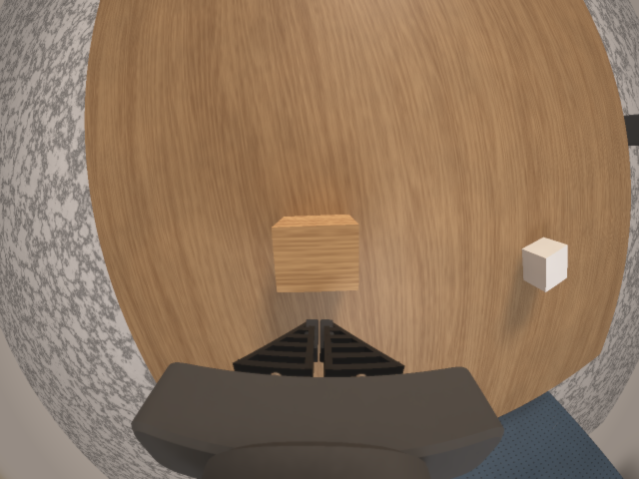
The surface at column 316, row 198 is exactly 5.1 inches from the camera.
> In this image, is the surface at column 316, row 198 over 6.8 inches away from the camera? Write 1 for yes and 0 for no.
0
